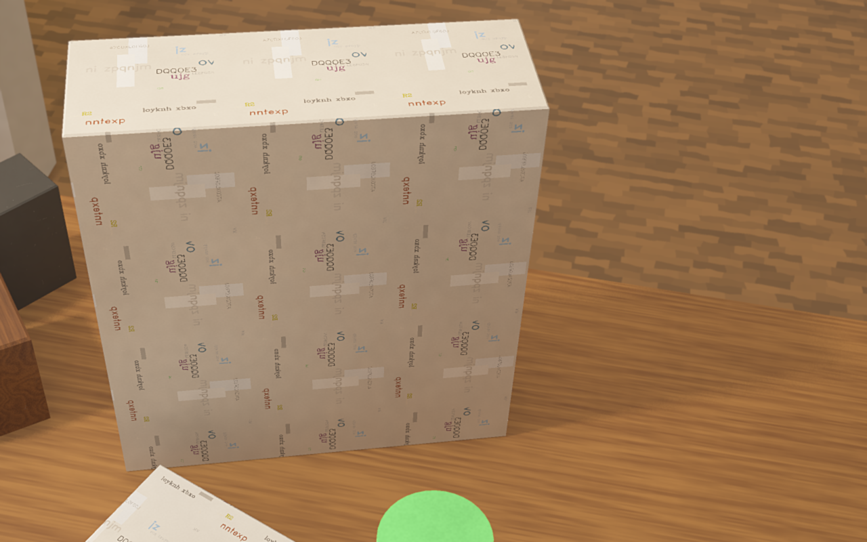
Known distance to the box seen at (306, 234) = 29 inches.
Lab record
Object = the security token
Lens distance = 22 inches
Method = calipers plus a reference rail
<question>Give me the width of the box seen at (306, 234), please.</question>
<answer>About 9.8 inches.</answer>
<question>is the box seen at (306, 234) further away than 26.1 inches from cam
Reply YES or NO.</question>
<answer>YES.</answer>
